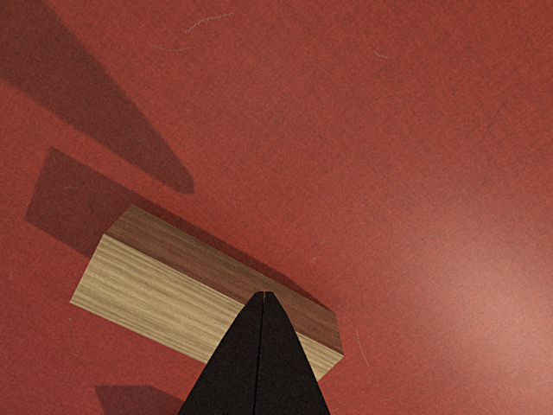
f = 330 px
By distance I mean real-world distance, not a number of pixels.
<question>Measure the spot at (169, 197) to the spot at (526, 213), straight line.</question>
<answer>That's roughly 18cm.</answer>
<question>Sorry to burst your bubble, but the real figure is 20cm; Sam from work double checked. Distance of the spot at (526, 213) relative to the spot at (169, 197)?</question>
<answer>Straight line: 20cm.</answer>
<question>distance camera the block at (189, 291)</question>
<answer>That's 17.3cm.</answer>
